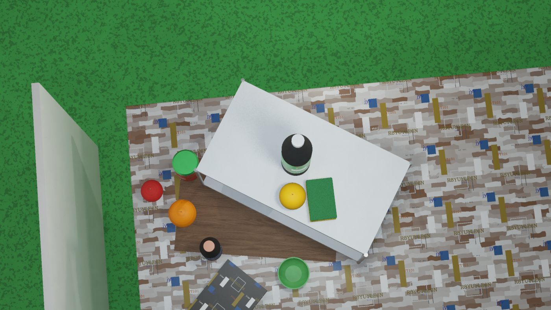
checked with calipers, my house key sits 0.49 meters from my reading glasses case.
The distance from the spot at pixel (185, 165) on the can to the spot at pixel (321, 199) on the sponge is 0.43 meters.
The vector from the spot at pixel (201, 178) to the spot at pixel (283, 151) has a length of 0.41 meters.
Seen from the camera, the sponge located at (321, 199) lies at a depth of 2.73 meters.
